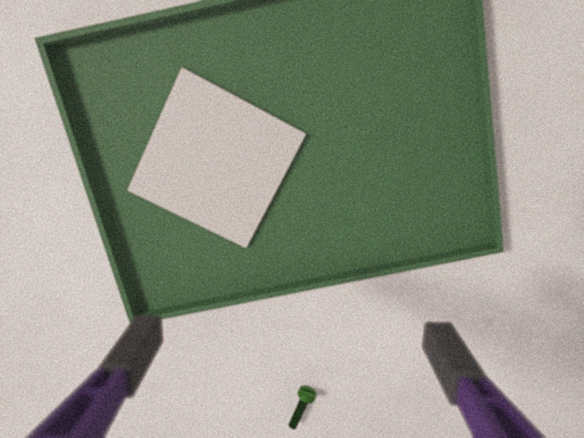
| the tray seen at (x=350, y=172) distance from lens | 19.4 cm |
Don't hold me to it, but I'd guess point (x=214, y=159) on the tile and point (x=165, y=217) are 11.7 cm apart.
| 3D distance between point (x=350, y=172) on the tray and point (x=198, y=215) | 6.9 cm |
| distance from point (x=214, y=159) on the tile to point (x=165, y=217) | 3.5 cm |
